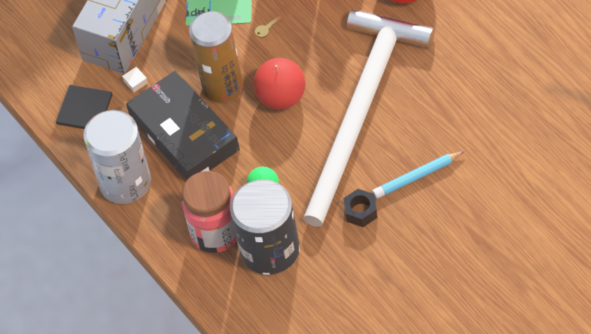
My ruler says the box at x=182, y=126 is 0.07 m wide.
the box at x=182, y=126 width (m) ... 0.07
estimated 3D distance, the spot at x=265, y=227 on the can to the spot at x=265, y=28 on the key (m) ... 0.32
